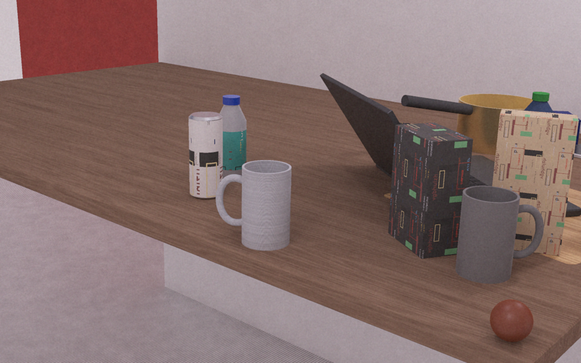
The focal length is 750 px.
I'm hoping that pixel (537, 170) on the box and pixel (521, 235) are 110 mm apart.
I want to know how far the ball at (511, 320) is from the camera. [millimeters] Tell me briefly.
The ball at (511, 320) has a depth from the camera of 760 mm.
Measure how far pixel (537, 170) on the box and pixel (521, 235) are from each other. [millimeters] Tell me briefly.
Measured point to point, pixel (537, 170) on the box and pixel (521, 235) are 92 mm apart.
